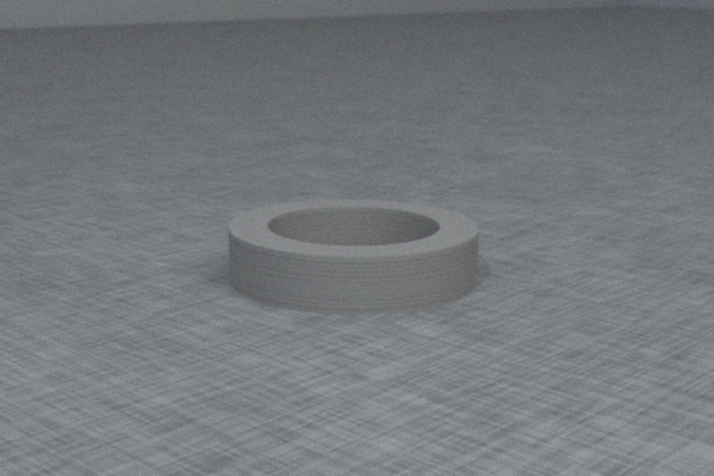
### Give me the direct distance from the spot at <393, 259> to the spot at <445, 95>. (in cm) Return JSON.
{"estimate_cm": 78.1}

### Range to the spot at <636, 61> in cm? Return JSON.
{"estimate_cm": 166.6}

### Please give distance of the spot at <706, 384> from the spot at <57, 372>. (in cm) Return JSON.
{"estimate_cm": 21.8}

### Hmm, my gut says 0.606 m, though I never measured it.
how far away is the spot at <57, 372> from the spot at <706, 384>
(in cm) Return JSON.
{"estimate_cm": 21.8}

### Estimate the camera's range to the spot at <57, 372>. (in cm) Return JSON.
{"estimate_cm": 37.3}

